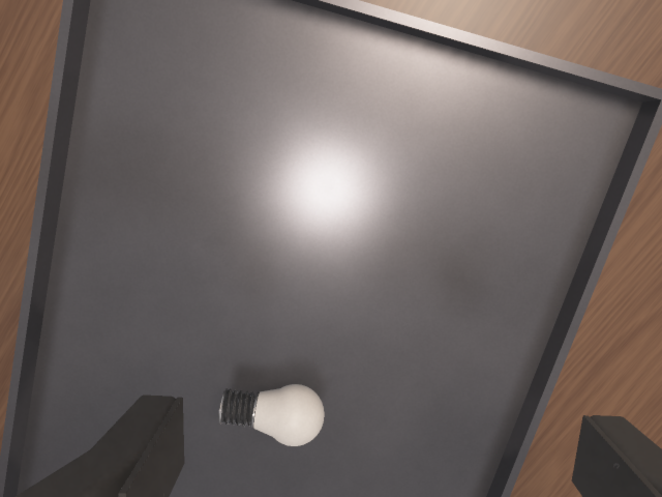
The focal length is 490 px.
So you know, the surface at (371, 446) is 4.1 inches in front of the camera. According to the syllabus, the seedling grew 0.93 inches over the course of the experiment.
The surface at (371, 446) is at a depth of 4.1 inches.
